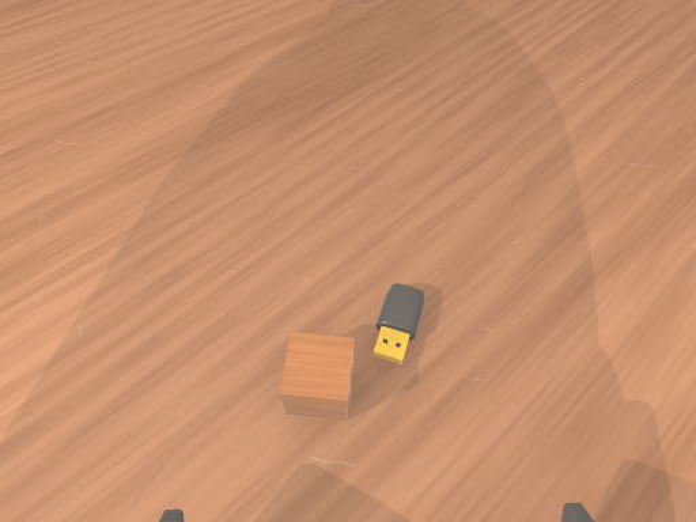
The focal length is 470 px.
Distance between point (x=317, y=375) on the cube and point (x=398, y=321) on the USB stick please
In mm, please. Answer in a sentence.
That's roughly 44 mm.
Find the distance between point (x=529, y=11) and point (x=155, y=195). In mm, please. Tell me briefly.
approx 294 mm
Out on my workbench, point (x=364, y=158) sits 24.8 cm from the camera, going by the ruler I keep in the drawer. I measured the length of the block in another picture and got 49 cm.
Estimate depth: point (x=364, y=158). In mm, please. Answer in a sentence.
The camera is 248 mm from point (x=364, y=158).
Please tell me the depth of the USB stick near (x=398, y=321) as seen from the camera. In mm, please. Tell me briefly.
183 mm from the camera.
